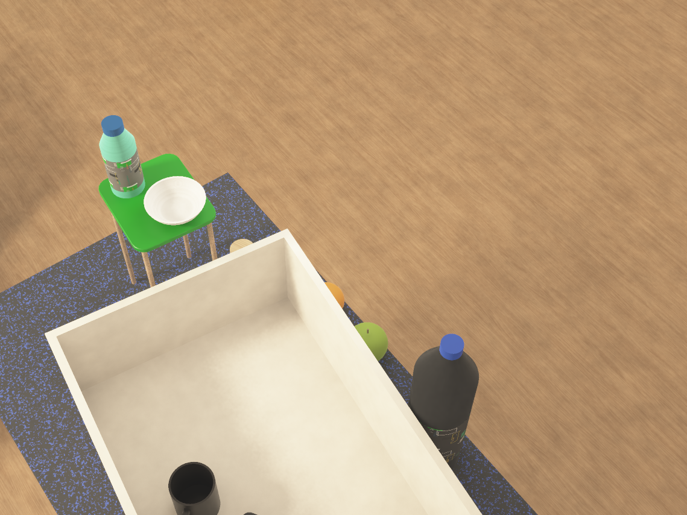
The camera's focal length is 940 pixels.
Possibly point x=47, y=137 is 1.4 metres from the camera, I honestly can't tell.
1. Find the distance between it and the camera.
2.75 metres
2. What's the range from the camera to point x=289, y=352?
1.54 metres
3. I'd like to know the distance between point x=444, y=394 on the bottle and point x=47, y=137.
1.9 metres
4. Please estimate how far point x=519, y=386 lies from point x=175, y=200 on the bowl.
1.18 metres
